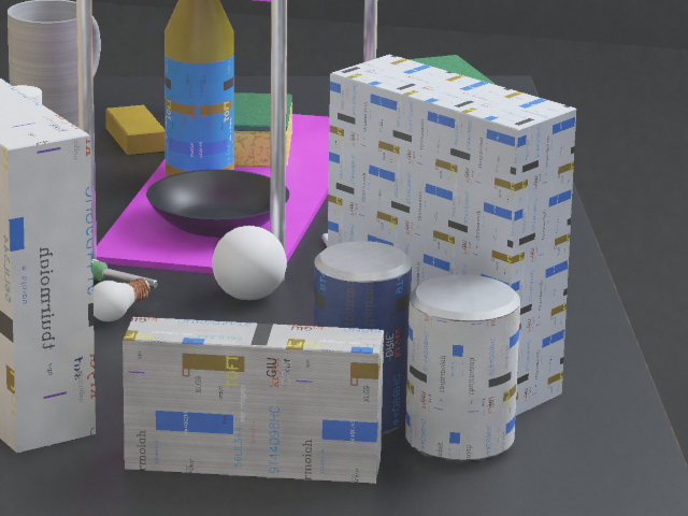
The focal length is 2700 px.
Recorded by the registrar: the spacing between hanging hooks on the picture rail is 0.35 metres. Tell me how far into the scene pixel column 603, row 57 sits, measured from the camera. Close to 4.93 metres.
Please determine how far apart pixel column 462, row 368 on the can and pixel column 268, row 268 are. I get 0.3 metres.
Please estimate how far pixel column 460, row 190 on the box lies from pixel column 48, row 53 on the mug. It's about 0.65 metres.
